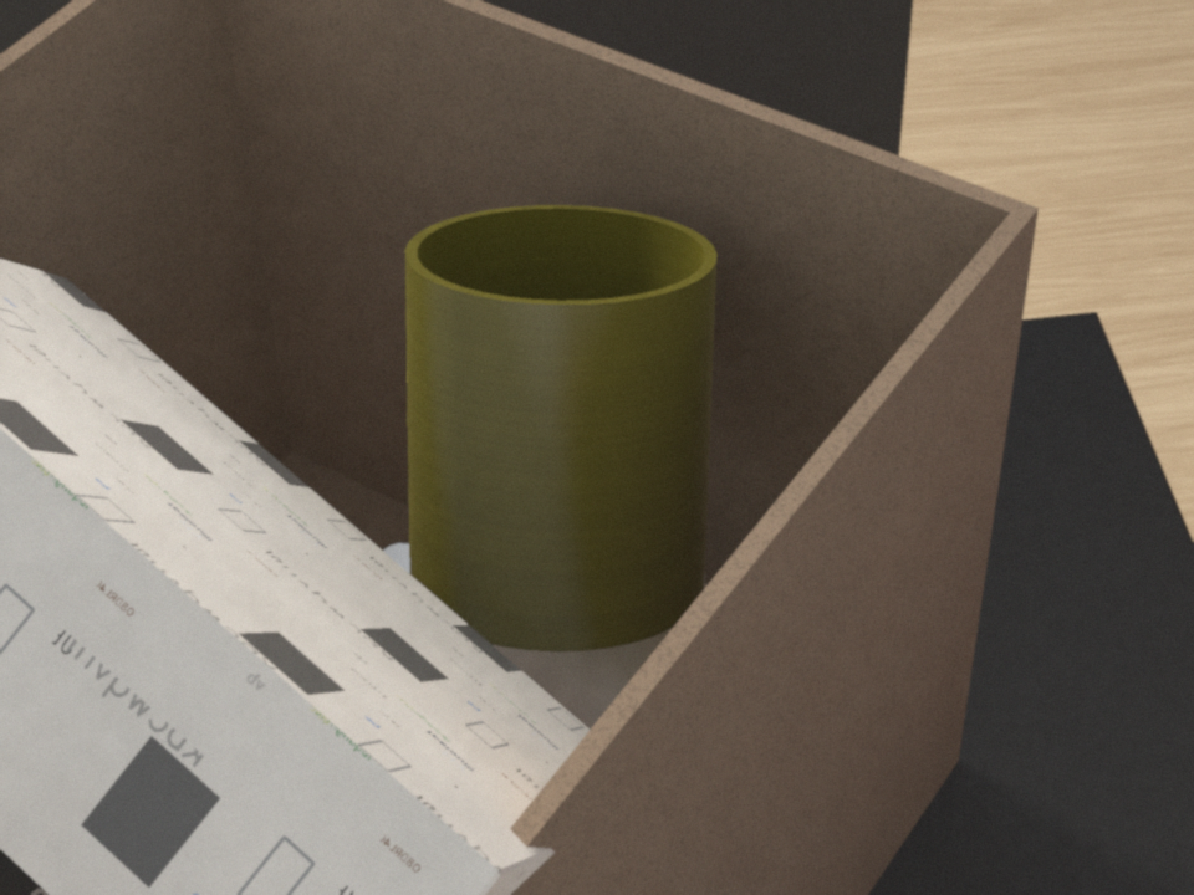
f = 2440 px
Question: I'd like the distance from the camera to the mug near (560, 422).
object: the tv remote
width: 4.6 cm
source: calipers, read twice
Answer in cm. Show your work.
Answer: Actual size ≈ 7.6 cm
Endpoints: (408, 428), (709, 428)
Size in the image = 709 - 408 = 301 px
Distance from the camera = focal length * actual size / size in the image = 2440 * 7.6 / 301 = 61.6 cm
